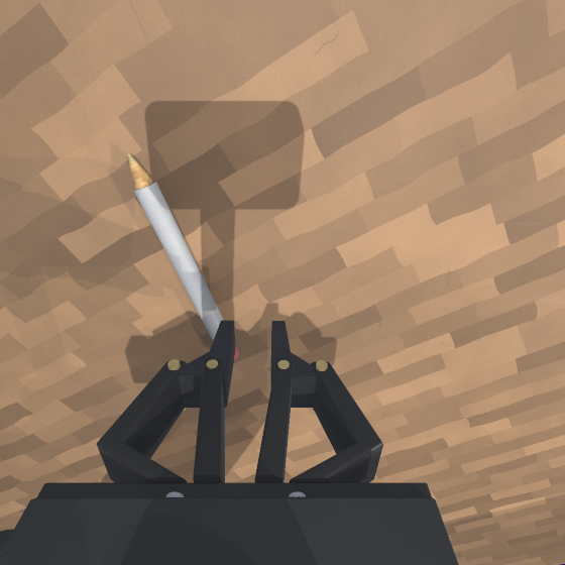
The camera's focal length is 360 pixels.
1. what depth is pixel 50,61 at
About 13.7 cm.
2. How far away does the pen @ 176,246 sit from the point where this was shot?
About 16.9 cm.
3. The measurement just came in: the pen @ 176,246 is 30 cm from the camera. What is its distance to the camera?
30 cm.
